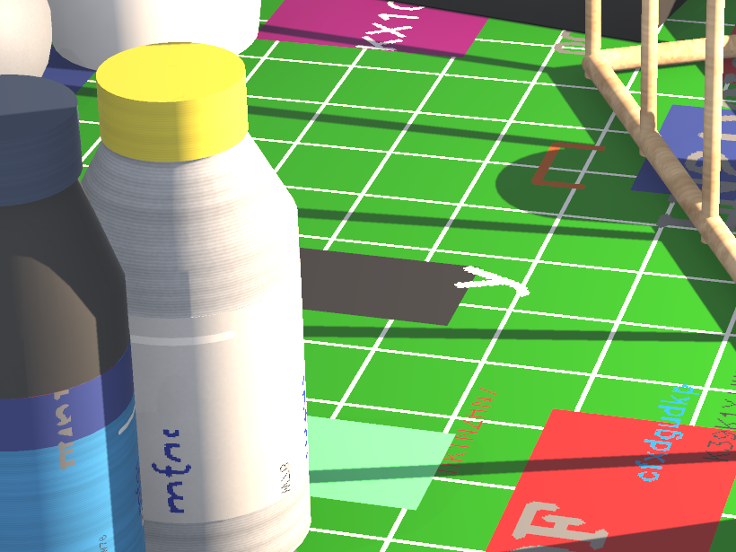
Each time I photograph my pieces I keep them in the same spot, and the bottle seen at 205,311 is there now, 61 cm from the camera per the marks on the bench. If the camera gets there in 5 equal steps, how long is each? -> It works out to 12.2 cm.
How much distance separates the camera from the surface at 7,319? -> 55.8 cm from the camera.
